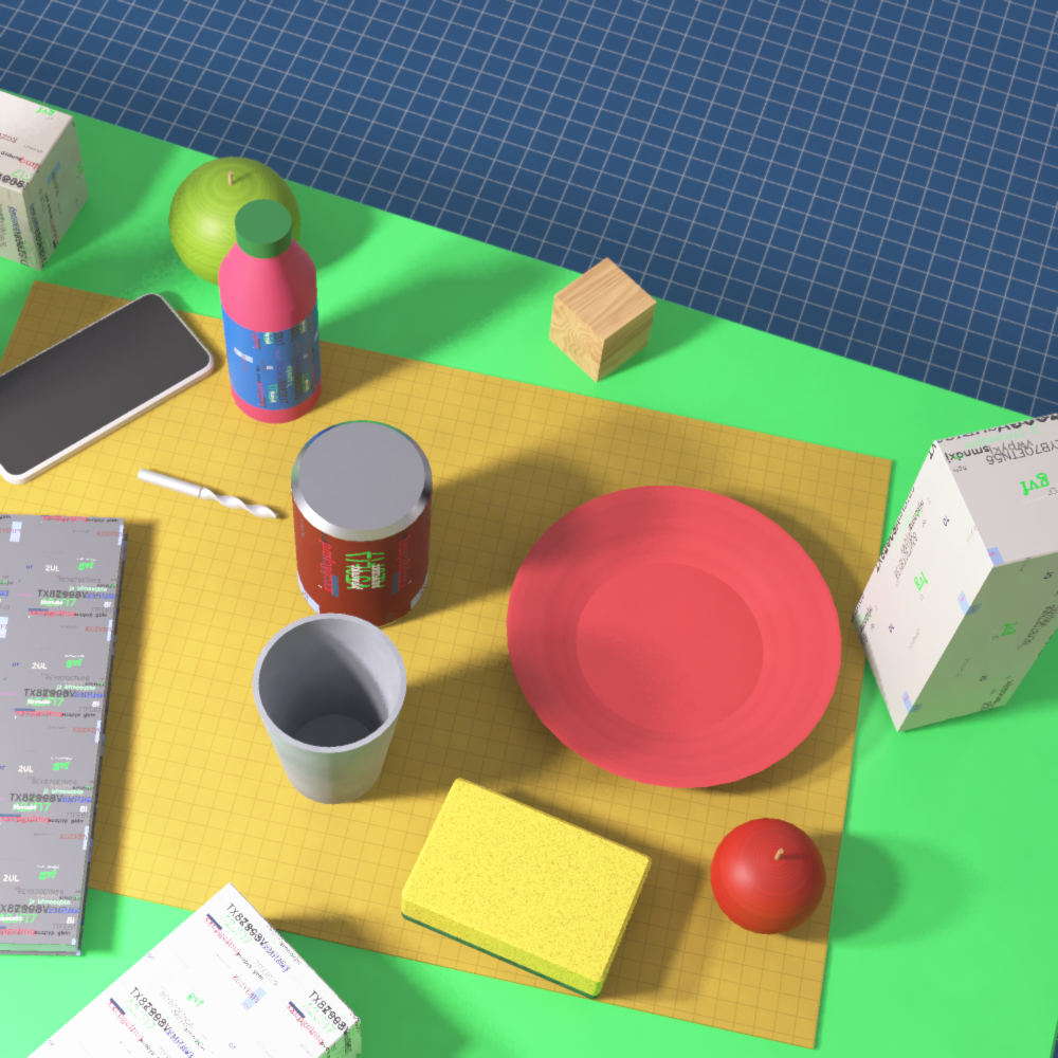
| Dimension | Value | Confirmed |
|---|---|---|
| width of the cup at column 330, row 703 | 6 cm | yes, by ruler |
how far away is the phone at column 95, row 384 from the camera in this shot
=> 93 cm
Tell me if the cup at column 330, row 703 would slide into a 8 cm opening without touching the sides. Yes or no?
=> yes
